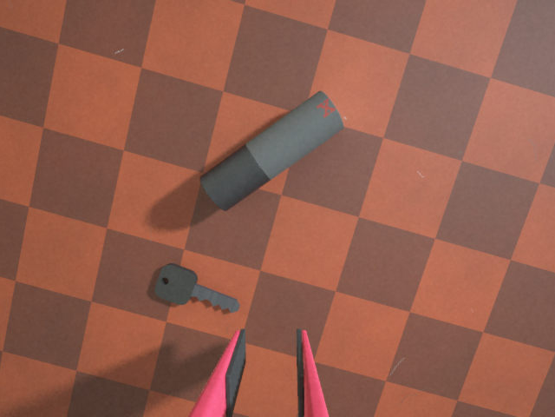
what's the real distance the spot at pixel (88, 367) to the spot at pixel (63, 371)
15mm

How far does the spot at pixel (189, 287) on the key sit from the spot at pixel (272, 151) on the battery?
86mm

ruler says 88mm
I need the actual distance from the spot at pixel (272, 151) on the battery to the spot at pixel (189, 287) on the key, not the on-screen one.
88mm

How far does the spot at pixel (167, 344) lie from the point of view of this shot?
171mm

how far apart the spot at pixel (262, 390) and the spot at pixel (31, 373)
134mm

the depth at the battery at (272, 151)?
134mm

